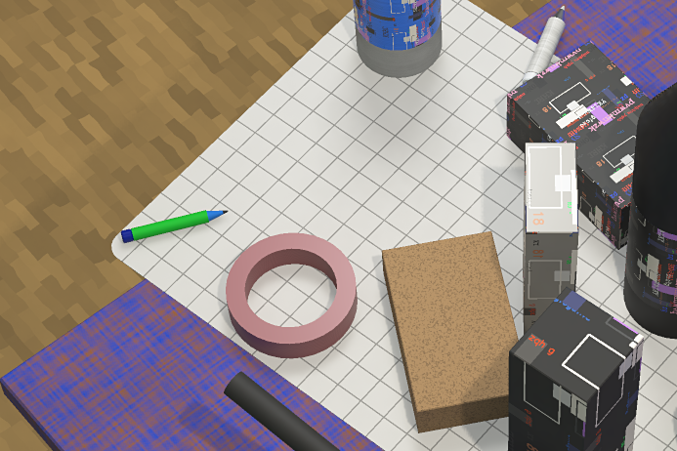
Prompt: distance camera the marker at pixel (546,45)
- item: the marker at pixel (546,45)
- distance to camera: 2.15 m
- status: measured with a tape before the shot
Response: 2.15 m.

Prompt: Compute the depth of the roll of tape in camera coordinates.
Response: Depth: 2.04 m.

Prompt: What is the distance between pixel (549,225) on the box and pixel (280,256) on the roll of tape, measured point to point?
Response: I get 0.28 m.

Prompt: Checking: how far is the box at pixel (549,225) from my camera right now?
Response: 1.86 m.

